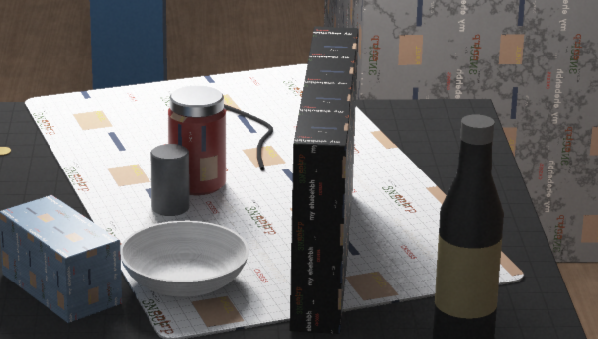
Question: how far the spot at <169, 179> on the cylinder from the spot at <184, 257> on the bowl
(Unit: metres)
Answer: About 0.11 m

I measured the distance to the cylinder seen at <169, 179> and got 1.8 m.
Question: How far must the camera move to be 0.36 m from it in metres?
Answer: 1.44 m

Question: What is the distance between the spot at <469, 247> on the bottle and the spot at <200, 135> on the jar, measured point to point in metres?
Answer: About 0.4 m

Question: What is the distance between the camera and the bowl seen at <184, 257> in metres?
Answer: About 1.73 m

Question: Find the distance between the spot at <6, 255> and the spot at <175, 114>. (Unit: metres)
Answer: About 0.25 m

